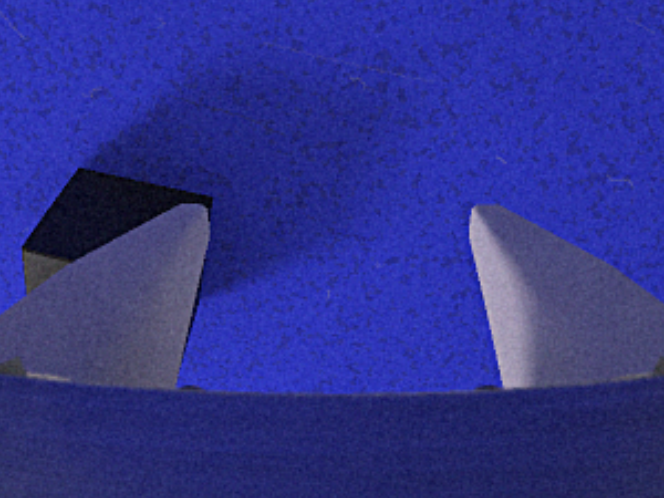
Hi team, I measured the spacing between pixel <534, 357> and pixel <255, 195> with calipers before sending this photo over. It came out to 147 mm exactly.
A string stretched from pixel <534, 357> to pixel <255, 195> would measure 147 mm.
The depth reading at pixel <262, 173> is 220 mm.
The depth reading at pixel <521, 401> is 61 mm.
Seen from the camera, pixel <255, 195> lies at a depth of 225 mm.
